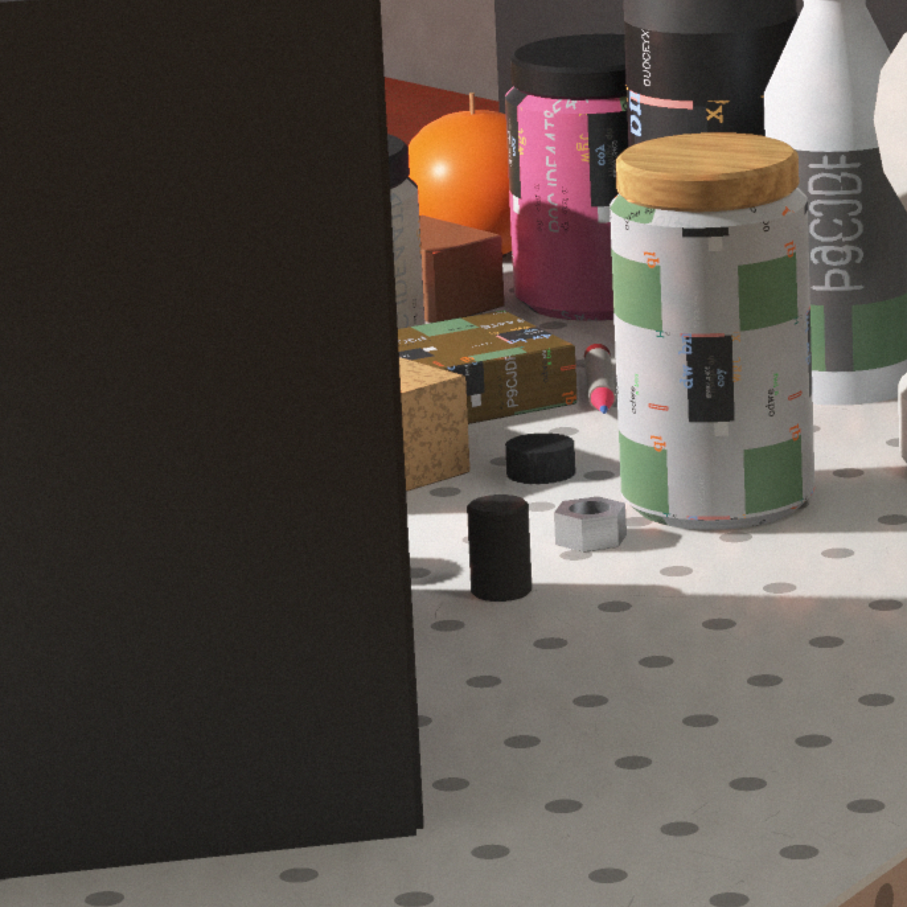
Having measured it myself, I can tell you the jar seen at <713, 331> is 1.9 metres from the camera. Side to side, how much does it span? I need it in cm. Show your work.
Depth ≈ 190.0 cm (given)
Endpoints: (615, 334), (809, 328)
Apparent size = √((809 - 615)² + (334 - 328)²) = 194 px
Focal length ≈ 4860 px
Real size = depth · apparent size / focal length = 190.0 · 194 / 4860 = 7.6 cm
